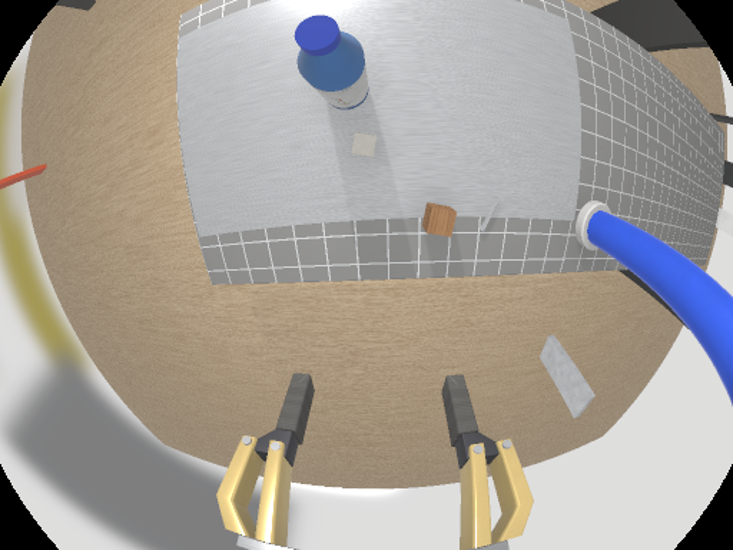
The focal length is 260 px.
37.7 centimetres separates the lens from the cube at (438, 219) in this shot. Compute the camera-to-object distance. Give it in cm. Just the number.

37.7

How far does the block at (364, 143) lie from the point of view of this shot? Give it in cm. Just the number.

33.7

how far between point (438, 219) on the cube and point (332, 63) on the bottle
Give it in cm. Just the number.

26.9

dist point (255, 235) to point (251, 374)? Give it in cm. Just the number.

214.6

